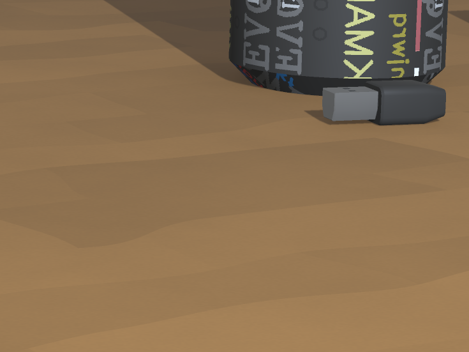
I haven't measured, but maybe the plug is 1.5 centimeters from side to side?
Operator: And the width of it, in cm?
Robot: 1.1
